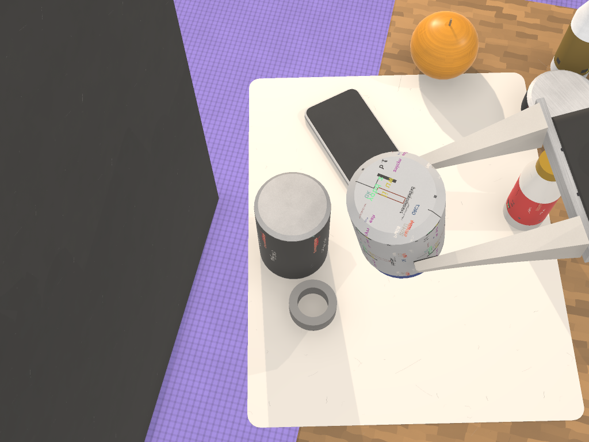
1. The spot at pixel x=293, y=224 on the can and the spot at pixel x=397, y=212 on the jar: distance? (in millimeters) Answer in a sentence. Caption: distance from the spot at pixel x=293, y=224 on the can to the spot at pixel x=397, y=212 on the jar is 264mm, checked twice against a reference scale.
Measured in 3D, the distance from the spot at pixel x=293, y=224 on the can to the spot at pixel x=397, y=212 on the jar is 264mm.
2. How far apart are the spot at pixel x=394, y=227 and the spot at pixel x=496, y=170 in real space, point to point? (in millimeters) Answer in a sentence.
The Euclidean distance from the spot at pixel x=394, y=227 to the spot at pixel x=496, y=170 measures 464mm.
